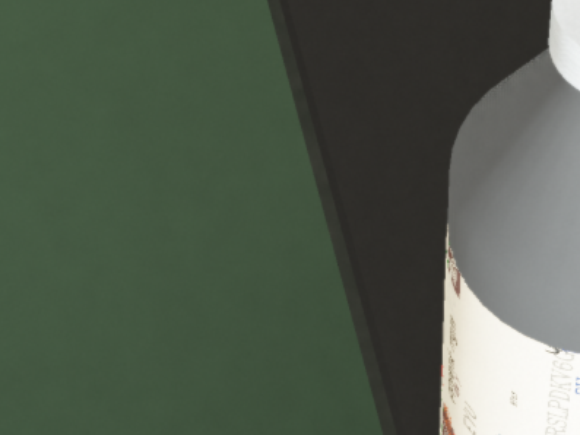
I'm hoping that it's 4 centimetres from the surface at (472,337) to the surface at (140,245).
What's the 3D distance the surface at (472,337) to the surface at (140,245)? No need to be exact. ~90 centimetres.
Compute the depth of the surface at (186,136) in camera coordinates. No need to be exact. ~152 centimetres.
